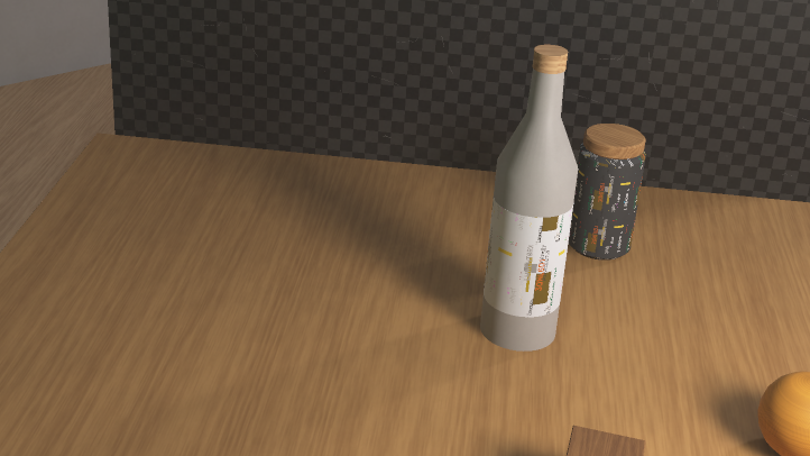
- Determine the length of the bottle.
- 30.7 cm
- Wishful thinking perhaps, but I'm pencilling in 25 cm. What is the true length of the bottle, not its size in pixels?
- 30.7 cm
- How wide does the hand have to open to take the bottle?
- 7.4 cm
